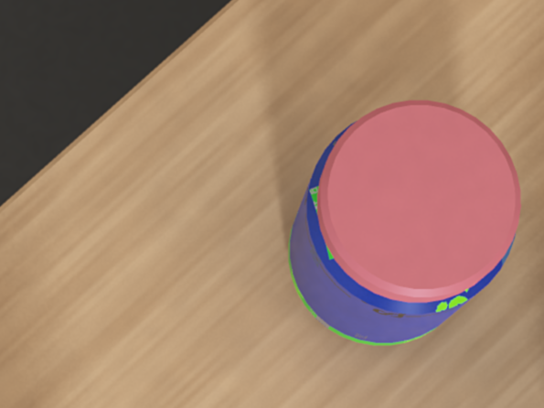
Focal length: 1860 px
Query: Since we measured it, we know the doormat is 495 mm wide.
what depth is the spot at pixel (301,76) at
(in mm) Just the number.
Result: 649
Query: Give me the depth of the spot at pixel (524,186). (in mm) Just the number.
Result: 646
